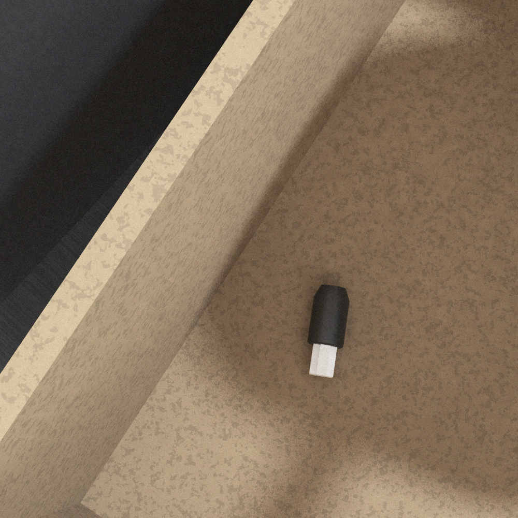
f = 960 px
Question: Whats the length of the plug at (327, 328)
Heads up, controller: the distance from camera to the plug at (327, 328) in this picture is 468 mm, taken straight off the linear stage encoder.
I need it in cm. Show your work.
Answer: Depth = 46.8 cm (as stated)
Opposite edges: (320, 375), (333, 285)
Apparent size = √((333 − 320)² + (375 − 285)²) = 91 px
Real size = depth × apparent size / focal length = 46.8 × 91 / 960 = 4.4 cm
